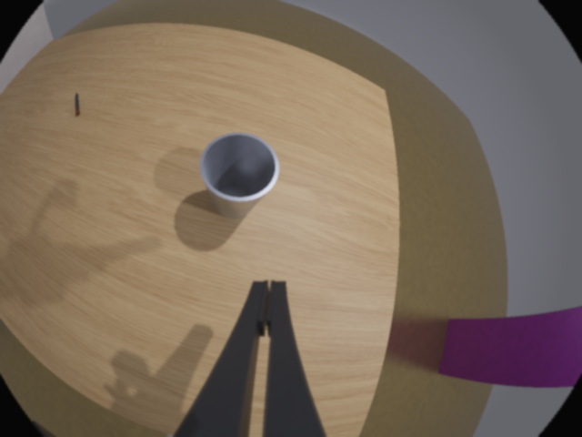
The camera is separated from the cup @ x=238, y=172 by 22.7 centimeters.
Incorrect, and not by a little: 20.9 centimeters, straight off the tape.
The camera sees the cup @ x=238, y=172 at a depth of 20.9 centimeters.
